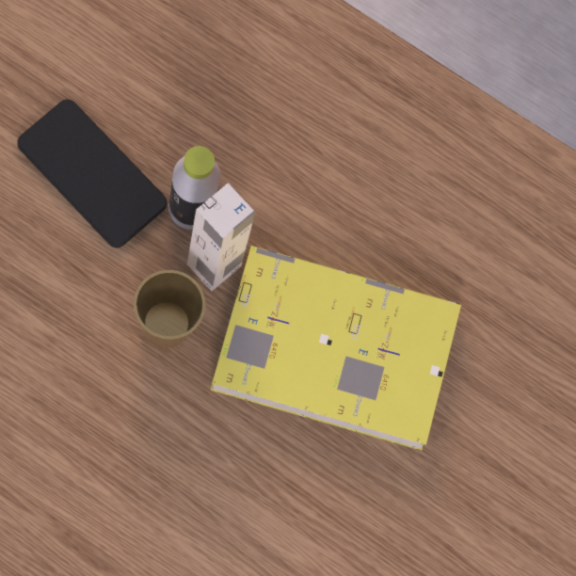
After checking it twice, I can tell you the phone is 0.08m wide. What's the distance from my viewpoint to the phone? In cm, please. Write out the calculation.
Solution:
Physical span = 8.0 cm, as given
Edge pixels: (65, 198), (118, 147)
Apparent span = sqrt((118 - 65)^2 + (198 - 147)^2) = 74 px
Focal length: about 2130 px
Distance from the camera = focal length * physical span / apparent span = 2130 * 8.0 / 74 = 230.3 cm
